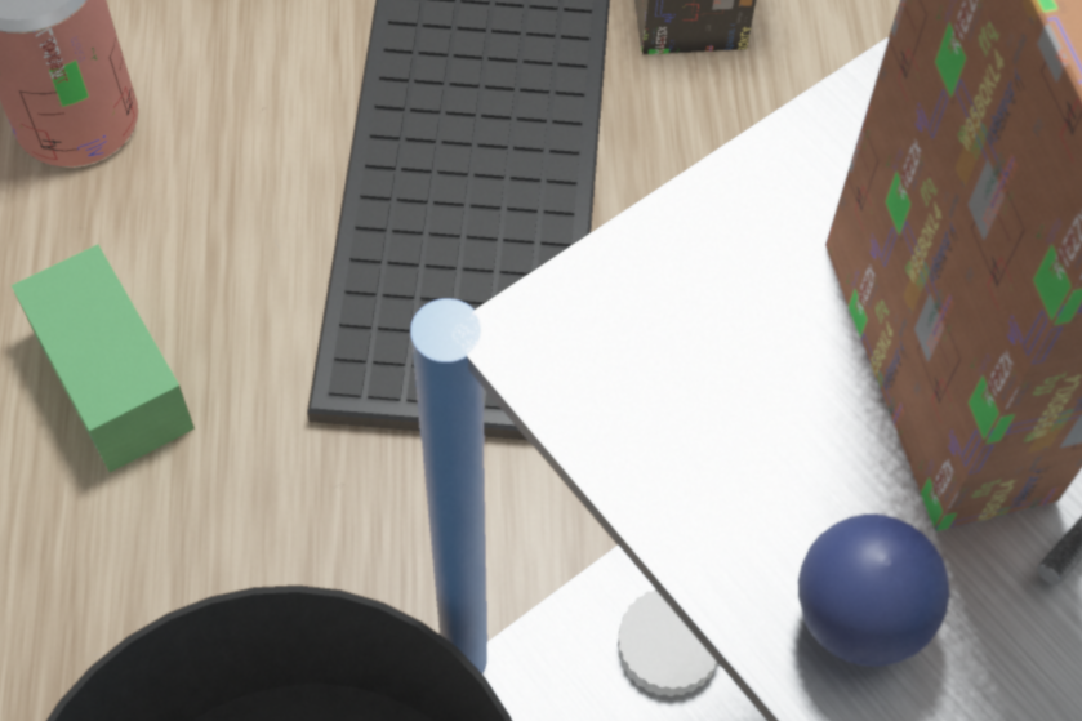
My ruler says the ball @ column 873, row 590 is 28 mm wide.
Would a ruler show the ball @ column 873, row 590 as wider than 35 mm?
no
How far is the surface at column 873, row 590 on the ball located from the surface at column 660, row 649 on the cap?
257 mm
